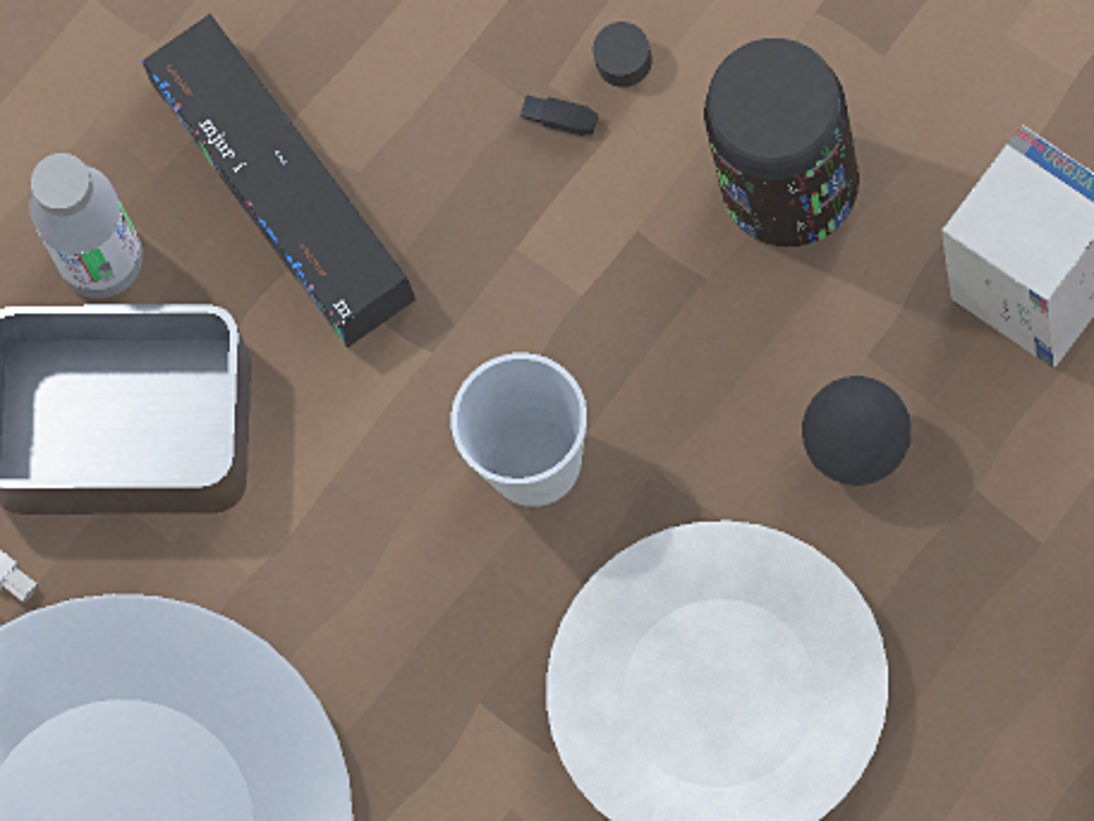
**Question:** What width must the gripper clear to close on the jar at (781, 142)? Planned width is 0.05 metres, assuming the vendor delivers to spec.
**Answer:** I'd say 0.07 metres.

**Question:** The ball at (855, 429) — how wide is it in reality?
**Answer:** 0.06 metres

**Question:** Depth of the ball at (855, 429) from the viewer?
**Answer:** 3.58 metres or so.

